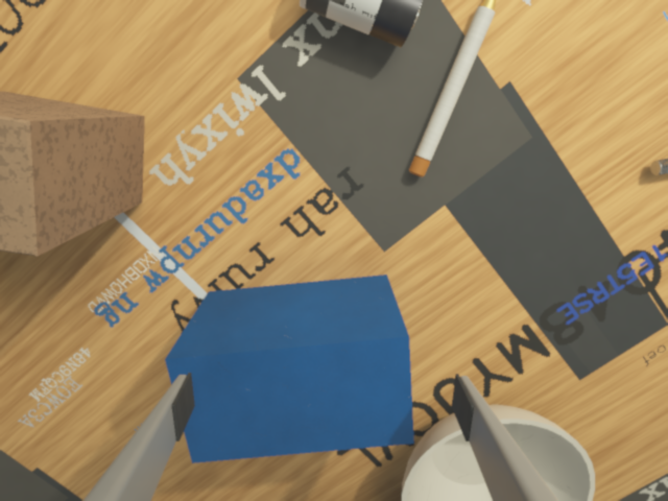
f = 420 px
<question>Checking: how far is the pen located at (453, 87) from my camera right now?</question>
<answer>206 millimetres</answer>
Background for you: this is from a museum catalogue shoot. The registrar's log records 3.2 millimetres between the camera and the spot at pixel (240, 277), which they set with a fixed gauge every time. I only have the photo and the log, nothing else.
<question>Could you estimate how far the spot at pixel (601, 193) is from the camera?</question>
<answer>233 millimetres</answer>
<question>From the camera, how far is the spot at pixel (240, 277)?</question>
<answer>3.2 millimetres can't be right. It looks like about 245 millimetres.</answer>
